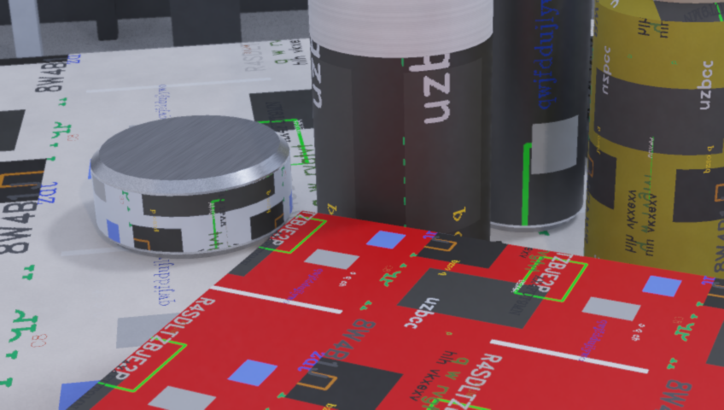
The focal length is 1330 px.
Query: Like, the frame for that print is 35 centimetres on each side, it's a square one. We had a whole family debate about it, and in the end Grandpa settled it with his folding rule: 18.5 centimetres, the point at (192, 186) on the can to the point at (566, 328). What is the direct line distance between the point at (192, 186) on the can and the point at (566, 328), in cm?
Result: 18.5
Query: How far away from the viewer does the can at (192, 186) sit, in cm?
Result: 45
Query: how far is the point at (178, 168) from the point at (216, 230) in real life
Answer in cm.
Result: 2.5
